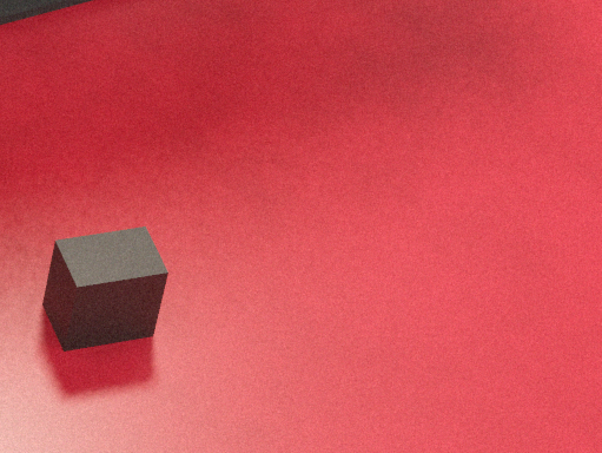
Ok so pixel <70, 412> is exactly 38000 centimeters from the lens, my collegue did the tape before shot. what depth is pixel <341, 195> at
178 centimeters or so.

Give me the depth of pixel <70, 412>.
I think there's been a mix-up: it looks like 162 centimeters, not 38000 centimeters.

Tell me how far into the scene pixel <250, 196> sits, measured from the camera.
The camera is 176 centimeters from pixel <250, 196>.

